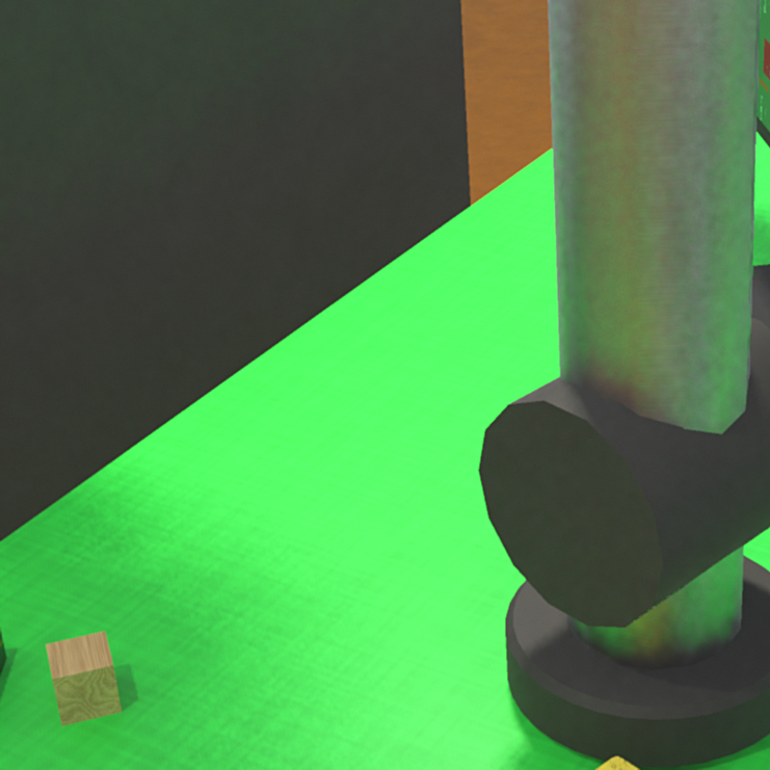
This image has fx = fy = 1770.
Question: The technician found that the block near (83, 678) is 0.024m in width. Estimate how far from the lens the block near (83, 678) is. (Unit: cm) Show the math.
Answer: Real size = 2.4 cm, as given
Edge pixels: (53, 684), (113, 672)
Size in the image = √((113 − 53)² + (684 − 672)²) = 61 px
Depth = focal length × real size / size in the image = 1770 × 2.4 / 61 = 69.6 cm
